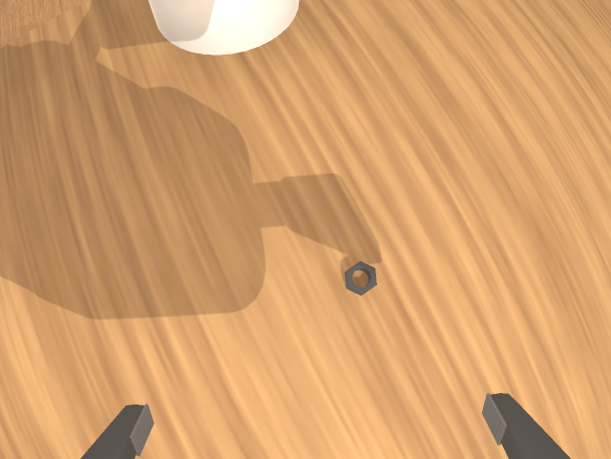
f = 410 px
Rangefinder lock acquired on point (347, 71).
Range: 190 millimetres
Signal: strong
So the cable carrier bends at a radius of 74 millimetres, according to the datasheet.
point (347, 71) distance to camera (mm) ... 190
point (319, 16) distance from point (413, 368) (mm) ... 179
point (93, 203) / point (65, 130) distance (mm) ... 44
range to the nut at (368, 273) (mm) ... 162
